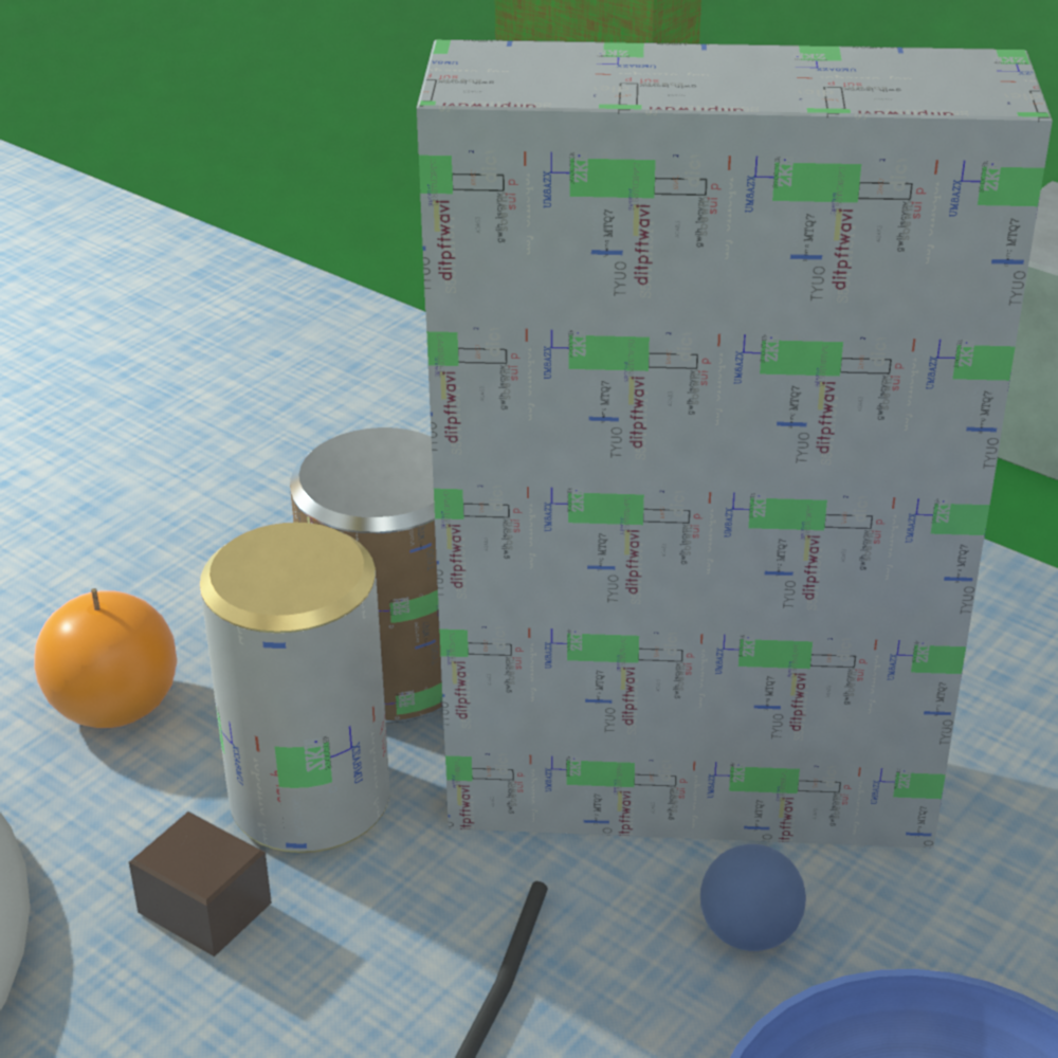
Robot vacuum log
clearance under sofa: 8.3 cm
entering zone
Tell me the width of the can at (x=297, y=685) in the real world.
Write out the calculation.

Depth ≈ 74.9 cm
Edge pixels: (214, 693), (382, 681)
Apparent span = √((382 − 214)² + (693 − 681)²) = 168 px
Focal length ≈ 1940 px
Physical span = depth × apparent span / focal length = 74.9 × 168 / 1940 = 6.5 cm
